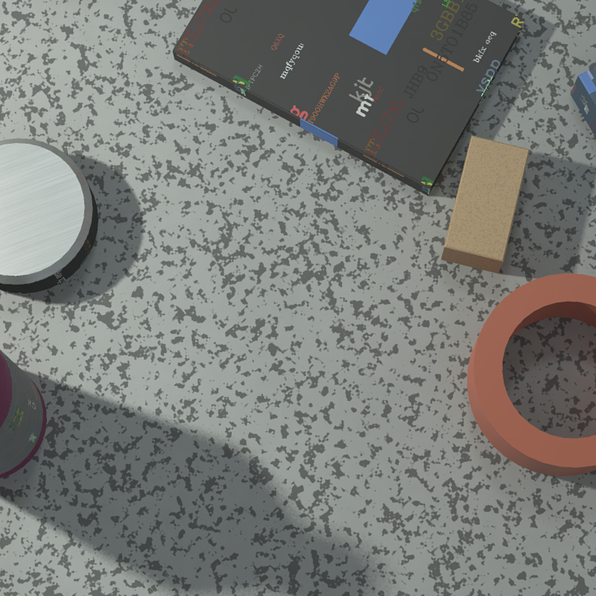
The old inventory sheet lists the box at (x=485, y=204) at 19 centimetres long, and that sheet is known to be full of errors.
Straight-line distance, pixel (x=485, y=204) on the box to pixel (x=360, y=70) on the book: 11.1 centimetres.
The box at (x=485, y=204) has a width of 3.4 centimetres.
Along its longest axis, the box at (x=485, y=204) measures 7.2 centimetres.
